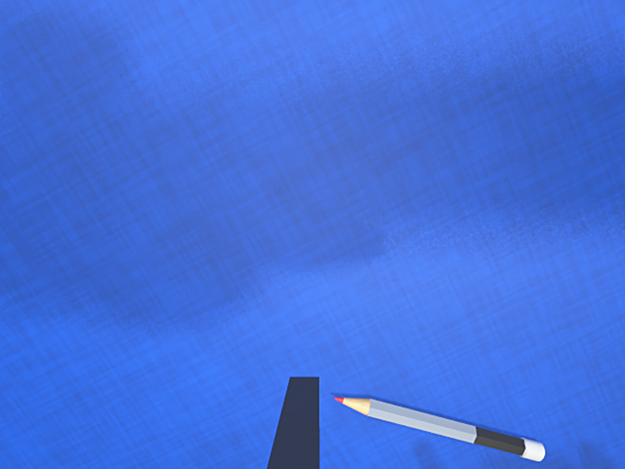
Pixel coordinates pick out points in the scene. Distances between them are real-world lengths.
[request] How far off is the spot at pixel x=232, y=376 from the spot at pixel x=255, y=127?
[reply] 120 mm
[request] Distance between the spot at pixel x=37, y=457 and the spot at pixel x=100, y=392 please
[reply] 51 mm
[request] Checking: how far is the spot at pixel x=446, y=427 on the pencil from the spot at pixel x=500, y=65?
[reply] 170 mm
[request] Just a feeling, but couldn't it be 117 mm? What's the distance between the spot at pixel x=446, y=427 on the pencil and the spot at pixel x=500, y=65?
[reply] 170 mm
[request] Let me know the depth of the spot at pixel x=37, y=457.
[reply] 236 mm
